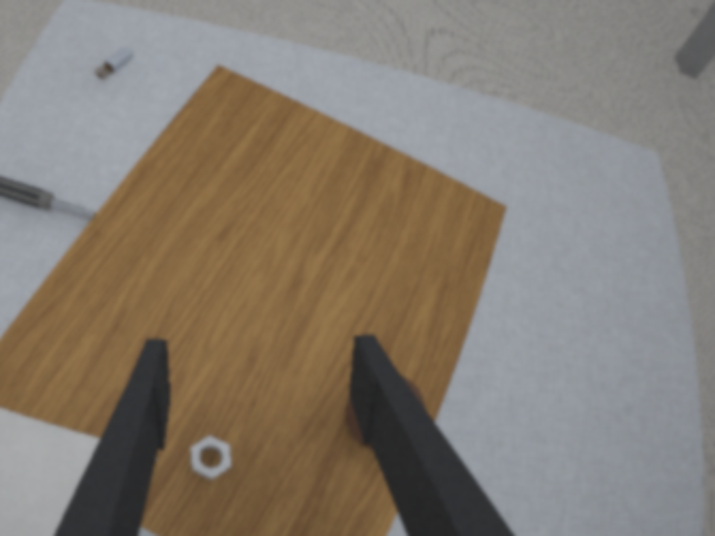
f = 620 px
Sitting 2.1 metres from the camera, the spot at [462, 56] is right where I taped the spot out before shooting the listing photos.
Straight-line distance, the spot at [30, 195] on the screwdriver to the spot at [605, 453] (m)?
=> 0.59 metres
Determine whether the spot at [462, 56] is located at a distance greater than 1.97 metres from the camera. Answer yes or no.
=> Yes
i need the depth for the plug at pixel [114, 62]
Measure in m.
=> 0.59 metres
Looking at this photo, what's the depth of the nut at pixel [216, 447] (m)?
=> 0.45 metres
